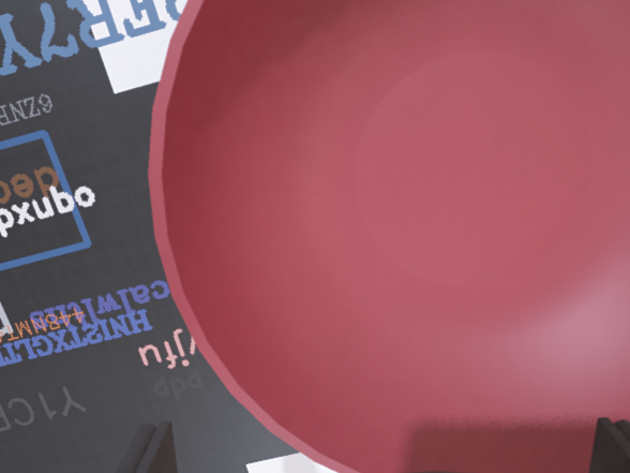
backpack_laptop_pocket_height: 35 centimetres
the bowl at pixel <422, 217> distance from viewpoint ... 16.1 centimetres
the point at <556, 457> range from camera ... 14.5 centimetres
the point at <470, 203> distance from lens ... 15.9 centimetres
